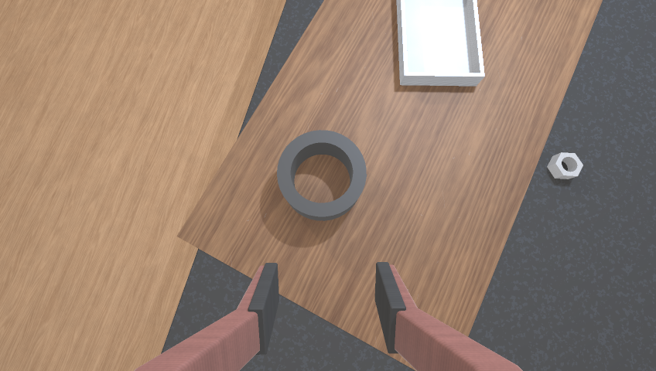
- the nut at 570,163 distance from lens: 429 mm
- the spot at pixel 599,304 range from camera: 398 mm
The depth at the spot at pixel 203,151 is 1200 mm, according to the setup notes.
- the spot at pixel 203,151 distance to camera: 1200 mm
